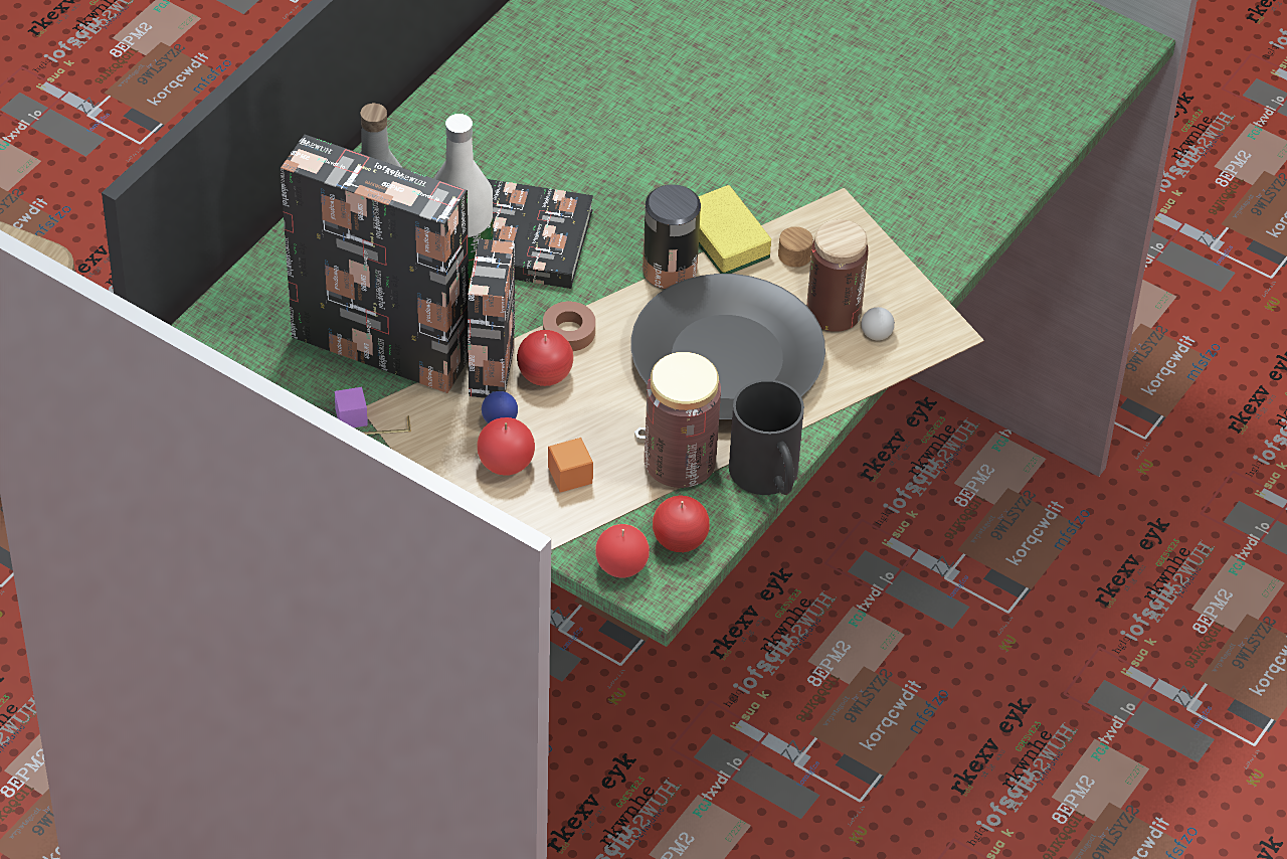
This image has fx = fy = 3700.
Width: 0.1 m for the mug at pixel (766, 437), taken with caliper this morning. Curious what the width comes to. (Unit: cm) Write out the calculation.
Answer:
Actual size = 10.0 cm, as given
So the width is 10.0 cm.
